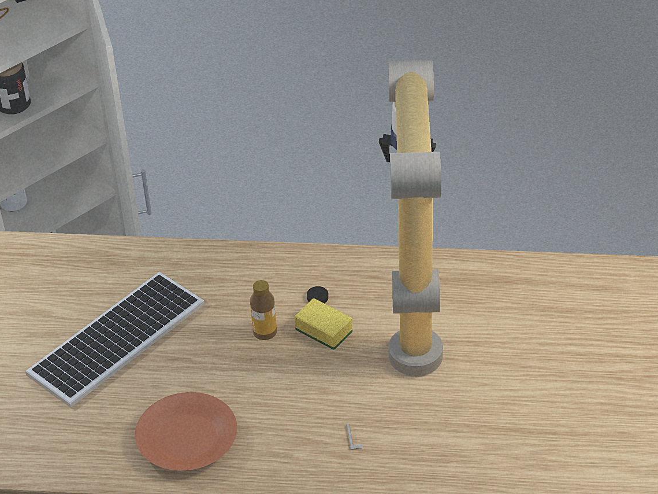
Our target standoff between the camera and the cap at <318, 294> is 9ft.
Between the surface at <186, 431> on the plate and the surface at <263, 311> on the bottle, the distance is 0.9ft.
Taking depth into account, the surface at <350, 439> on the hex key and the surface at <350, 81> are 7.5ft apart.
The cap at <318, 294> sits 10.8ft from the camera.
